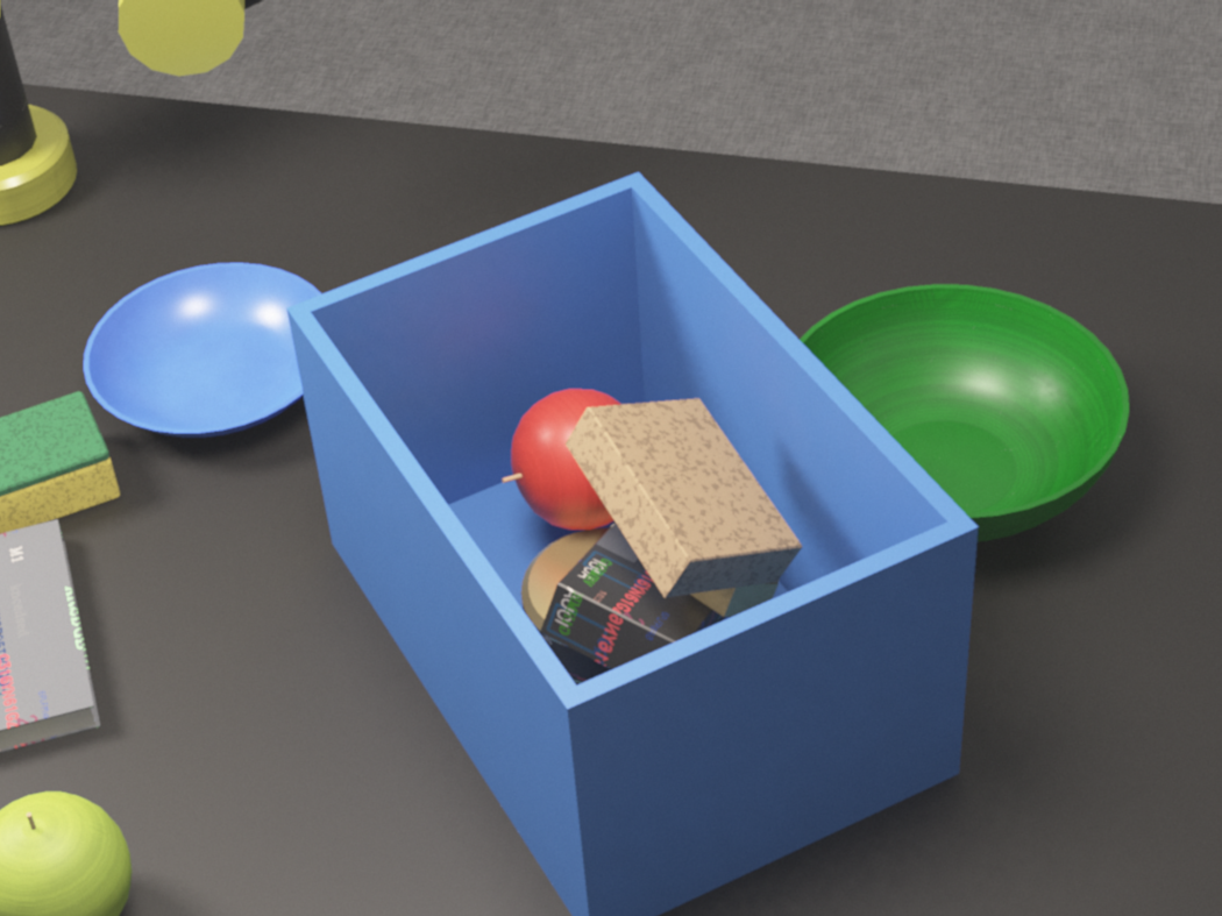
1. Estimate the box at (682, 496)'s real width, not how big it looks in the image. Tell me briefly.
10.3 cm
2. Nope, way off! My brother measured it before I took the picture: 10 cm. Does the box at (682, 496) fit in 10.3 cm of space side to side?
Yes
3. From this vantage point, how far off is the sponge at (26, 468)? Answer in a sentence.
It's 126.6 cm away.
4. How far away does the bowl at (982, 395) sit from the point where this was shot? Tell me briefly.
126 cm from the camera.
